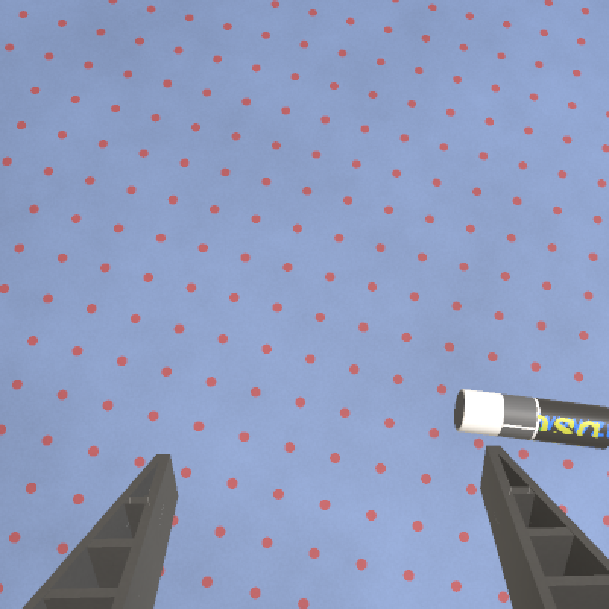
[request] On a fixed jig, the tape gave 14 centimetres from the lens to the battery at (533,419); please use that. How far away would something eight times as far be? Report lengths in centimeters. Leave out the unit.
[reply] 112
